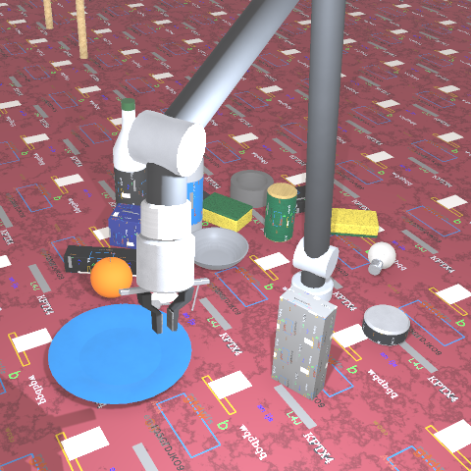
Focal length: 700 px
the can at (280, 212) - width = 2.5 inches
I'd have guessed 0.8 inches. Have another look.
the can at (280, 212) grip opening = 2.5 inches
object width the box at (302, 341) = 3.6 inches
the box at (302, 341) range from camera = 44.5 inches
